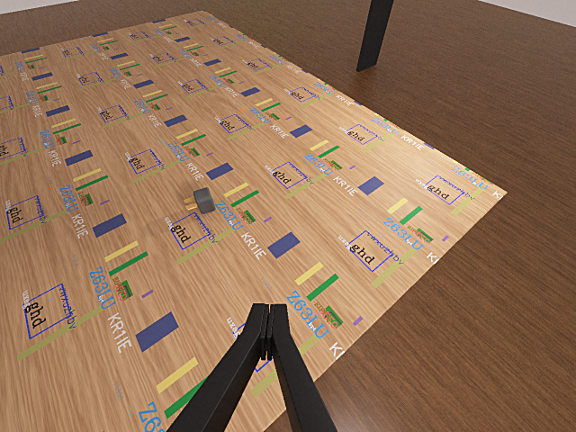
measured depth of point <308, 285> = 329 mm
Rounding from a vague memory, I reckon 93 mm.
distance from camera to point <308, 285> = 329 mm
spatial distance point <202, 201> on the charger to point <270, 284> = 155 mm
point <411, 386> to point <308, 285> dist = 842 mm
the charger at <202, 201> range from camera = 366 mm
